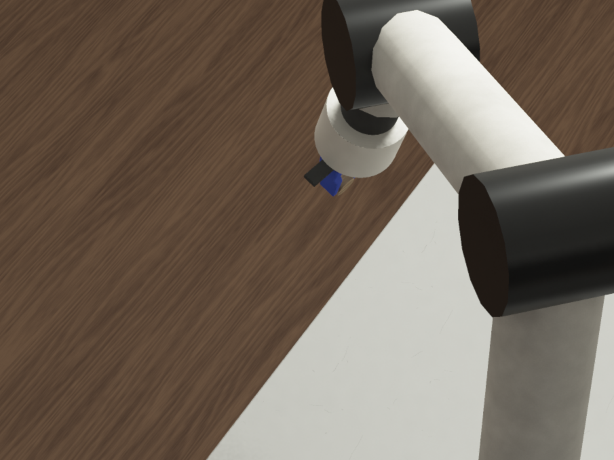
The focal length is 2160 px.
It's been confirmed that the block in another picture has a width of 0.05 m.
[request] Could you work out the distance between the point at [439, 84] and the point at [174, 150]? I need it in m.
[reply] 1.95 m
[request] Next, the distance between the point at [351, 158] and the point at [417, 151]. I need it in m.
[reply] 1.64 m
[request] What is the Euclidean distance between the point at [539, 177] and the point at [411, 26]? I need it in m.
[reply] 0.37 m
